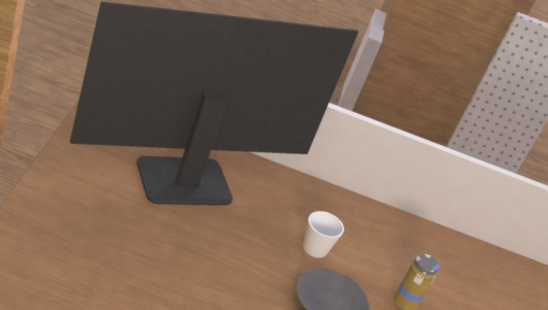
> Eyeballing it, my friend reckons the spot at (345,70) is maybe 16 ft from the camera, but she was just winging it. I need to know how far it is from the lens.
14.3 ft
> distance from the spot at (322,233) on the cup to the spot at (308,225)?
0.3 ft
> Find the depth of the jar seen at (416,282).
7 ft
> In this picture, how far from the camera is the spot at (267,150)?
7.6 ft
